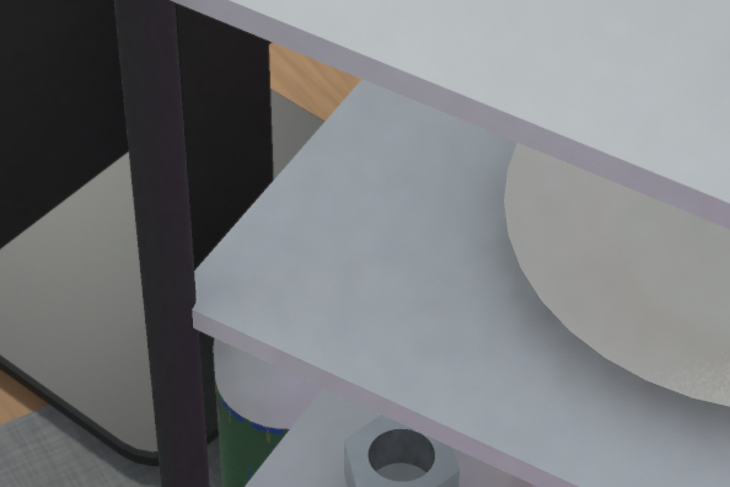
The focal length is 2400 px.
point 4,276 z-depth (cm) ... 114.8
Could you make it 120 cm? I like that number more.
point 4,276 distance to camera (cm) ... 114.8
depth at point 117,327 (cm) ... 112.6
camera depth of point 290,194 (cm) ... 80.1
